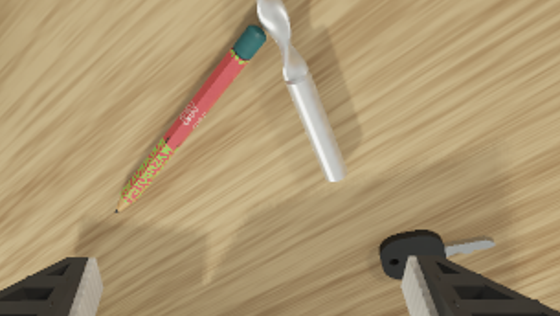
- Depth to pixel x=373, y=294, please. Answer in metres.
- Relative to the camera, pixel x=373, y=294 sits at a depth of 0.24 meters.
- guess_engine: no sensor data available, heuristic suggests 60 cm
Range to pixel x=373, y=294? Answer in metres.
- The range from the camera to pixel x=373, y=294 is 0.24 meters.
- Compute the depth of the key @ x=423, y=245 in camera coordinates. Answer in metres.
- The camera sees the key @ x=423, y=245 at a depth of 0.215 meters.
